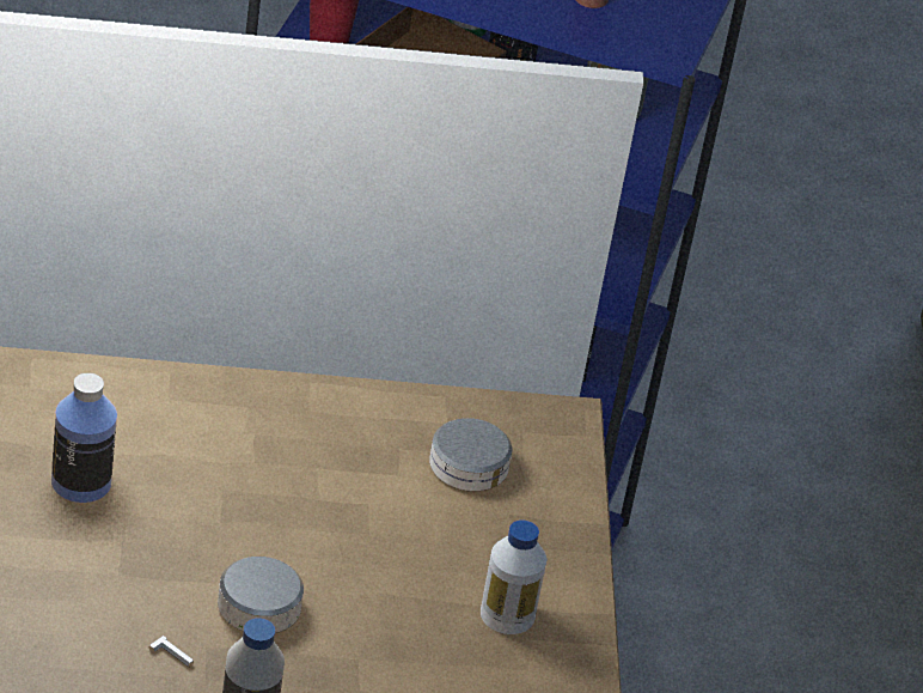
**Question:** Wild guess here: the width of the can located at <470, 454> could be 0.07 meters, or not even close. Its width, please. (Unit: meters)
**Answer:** 0.08 meters

